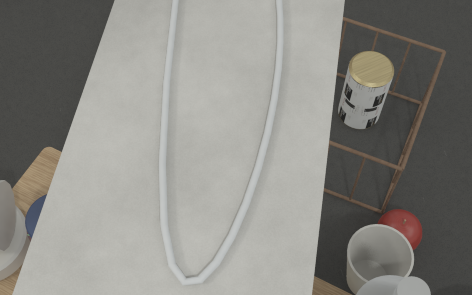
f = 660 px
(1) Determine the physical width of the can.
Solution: 6.4 centimetres
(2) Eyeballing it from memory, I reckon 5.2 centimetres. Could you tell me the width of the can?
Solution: 6.4 centimetres
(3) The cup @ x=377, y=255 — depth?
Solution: 91.8 centimetres
